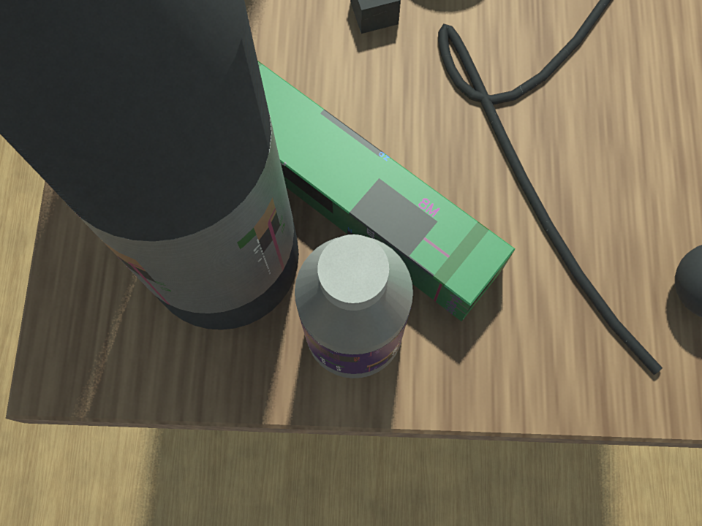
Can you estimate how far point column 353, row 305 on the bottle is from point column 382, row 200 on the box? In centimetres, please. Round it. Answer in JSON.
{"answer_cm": 11}

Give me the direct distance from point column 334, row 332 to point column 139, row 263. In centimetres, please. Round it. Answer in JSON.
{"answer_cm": 9}

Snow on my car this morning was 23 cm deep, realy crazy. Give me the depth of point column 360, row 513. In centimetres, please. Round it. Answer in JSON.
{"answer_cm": 127}

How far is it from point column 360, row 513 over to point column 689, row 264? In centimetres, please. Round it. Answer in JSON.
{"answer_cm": 95}

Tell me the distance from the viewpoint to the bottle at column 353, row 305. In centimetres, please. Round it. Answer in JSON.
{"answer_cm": 32}

